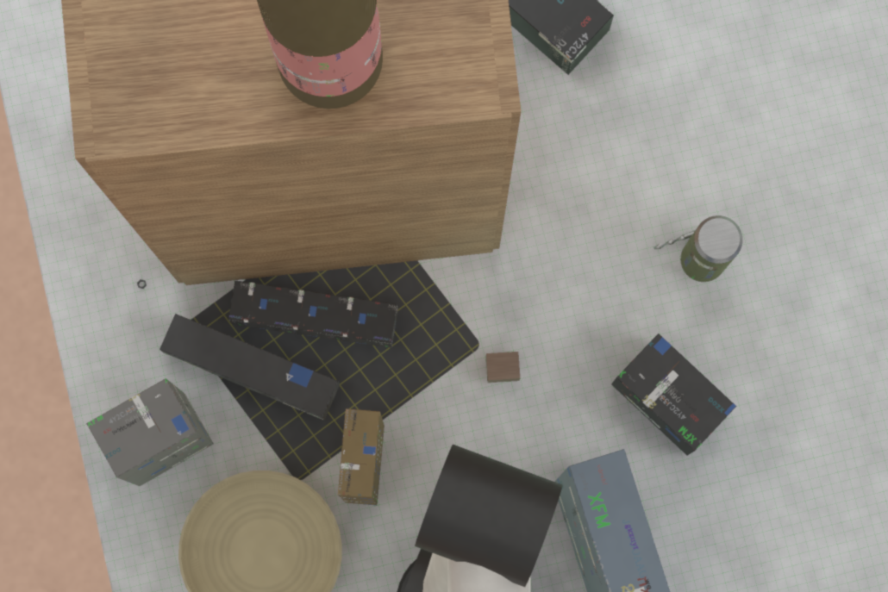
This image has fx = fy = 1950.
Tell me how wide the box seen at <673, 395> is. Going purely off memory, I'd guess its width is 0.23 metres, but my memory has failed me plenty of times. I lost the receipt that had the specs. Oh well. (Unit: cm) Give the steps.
Depth ≈ 215.4 cm
Edges: (650, 420), (697, 369)
Span in pixels = √((697 − 650)² + (420 − 369)²) = 69 px
Actual span = depth × span in pixels / focal length = 215.4 × 69 / 1950 = 7.6 cm
